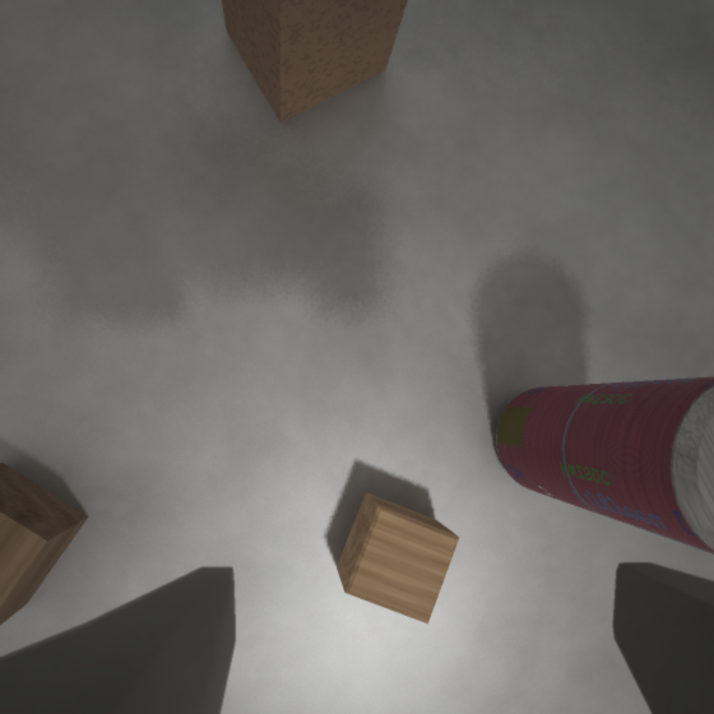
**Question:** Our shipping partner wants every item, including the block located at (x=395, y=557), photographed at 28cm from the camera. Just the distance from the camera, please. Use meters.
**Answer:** 0.23

